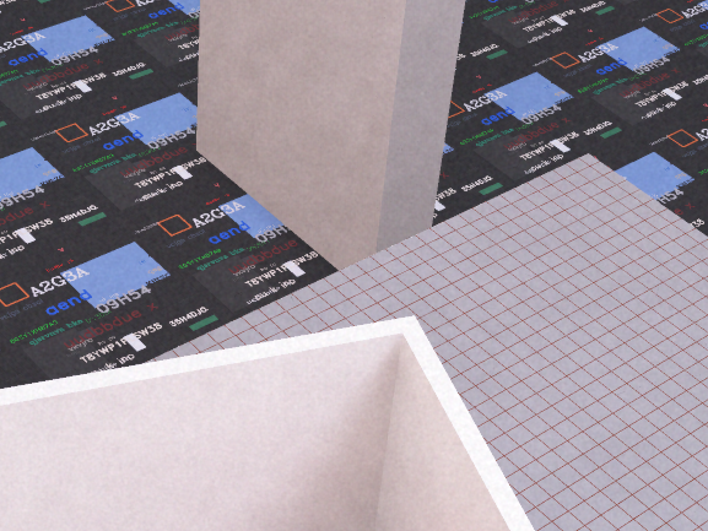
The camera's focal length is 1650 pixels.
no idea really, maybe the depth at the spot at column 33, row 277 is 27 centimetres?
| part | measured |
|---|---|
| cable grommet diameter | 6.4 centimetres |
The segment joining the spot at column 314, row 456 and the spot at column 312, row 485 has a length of 2 centimetres.
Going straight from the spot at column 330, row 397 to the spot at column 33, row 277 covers 166.5 centimetres.
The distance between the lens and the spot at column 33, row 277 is 238.2 centimetres.
